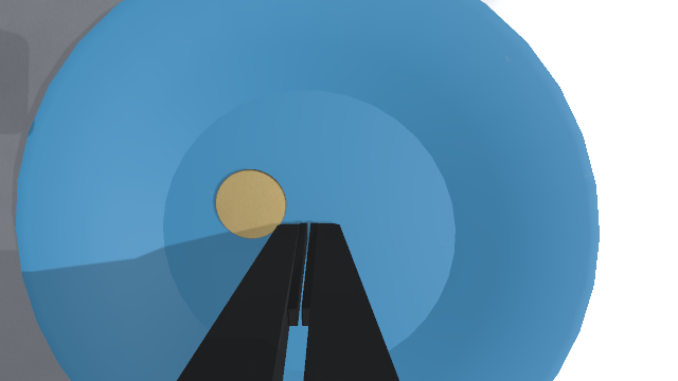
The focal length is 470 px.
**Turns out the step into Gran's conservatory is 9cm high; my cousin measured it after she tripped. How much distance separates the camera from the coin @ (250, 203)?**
14.6cm

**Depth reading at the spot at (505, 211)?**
13.9cm

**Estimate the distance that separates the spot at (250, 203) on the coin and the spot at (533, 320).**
9.2cm

